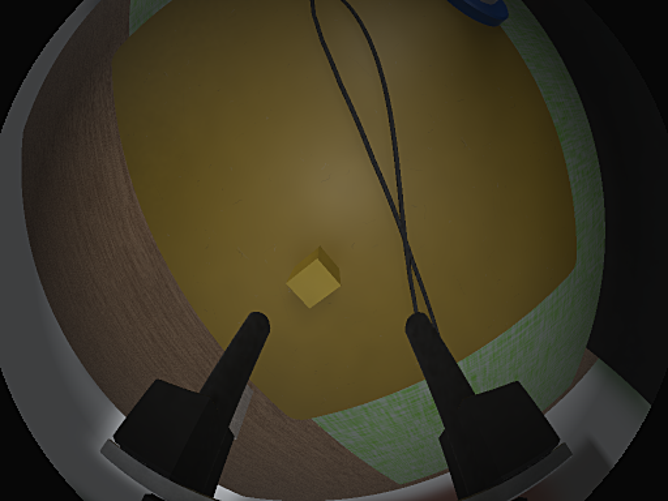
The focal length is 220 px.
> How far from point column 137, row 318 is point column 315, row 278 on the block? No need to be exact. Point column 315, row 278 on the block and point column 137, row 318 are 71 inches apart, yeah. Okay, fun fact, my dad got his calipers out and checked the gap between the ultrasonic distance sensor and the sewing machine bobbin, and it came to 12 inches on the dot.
71 inches
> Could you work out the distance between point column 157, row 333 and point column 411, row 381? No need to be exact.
Around 67 inches
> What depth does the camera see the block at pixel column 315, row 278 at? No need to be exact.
Around 5 inches
